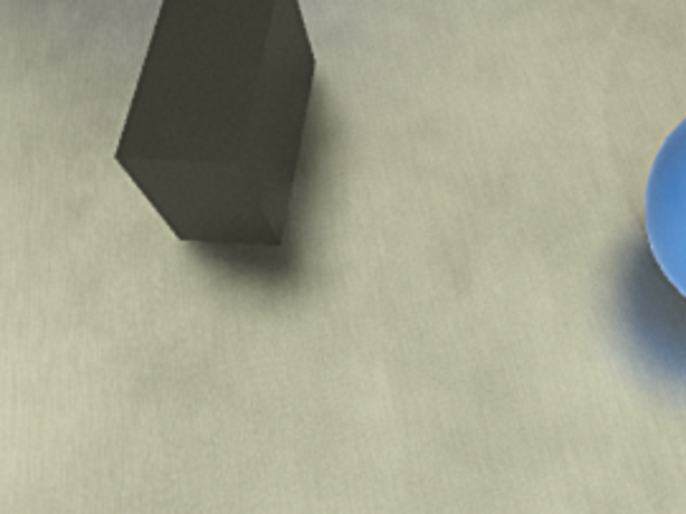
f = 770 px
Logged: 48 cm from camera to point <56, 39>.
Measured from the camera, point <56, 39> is 48 cm away.
